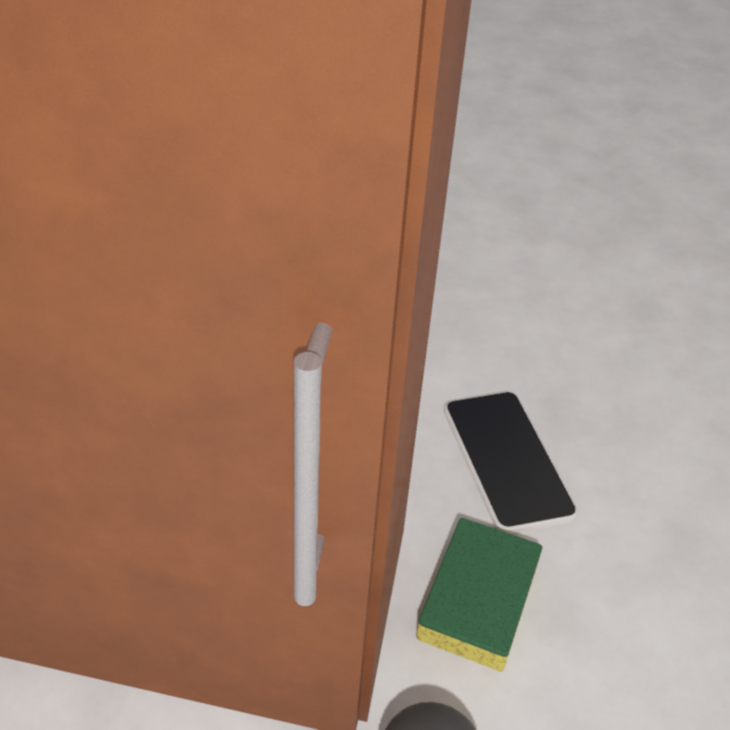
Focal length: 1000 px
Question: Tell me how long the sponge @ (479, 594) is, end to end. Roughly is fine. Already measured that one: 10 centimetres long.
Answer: Based on your figure, 10 centimetres.

